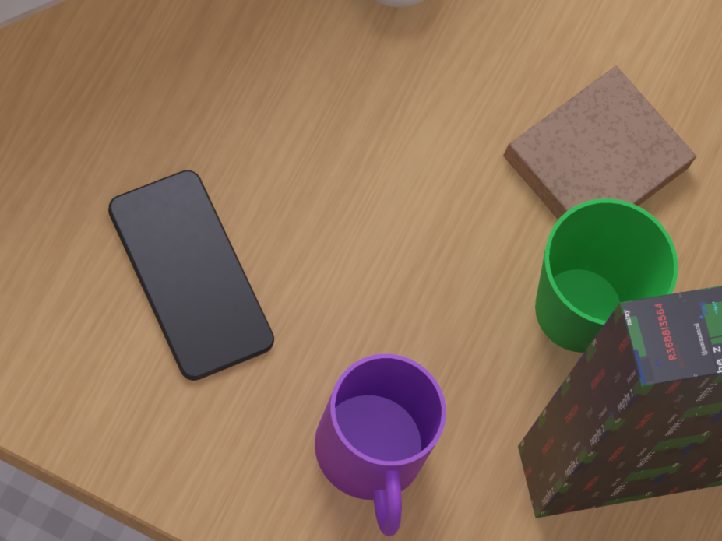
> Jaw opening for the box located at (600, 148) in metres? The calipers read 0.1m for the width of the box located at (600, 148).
0.1
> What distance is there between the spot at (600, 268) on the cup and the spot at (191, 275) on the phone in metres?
0.3
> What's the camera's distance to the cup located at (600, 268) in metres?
1.7
